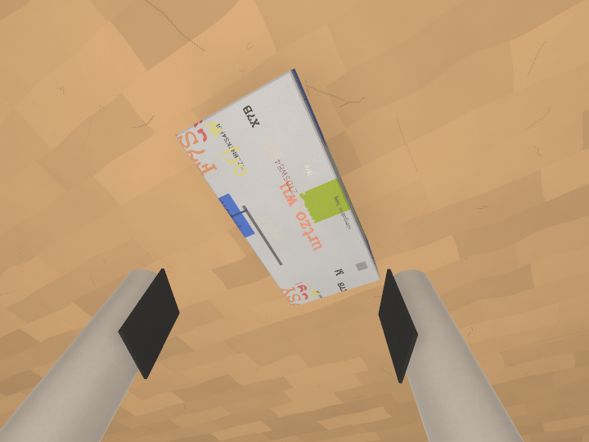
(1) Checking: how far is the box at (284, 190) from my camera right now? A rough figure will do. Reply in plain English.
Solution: It's about 13 cm away.
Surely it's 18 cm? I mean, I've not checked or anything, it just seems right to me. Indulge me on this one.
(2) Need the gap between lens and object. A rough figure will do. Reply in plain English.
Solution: I'd say 13 cm.
